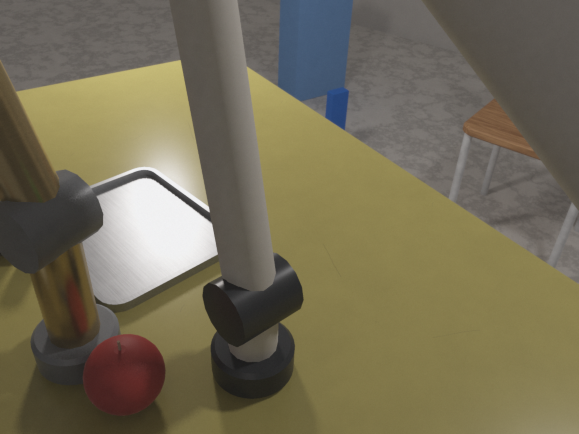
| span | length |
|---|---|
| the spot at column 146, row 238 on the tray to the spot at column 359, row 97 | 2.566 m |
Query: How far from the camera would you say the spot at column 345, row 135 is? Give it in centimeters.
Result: approximately 95.8 centimeters
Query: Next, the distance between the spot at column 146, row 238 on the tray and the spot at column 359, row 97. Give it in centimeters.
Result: 256.6 centimeters
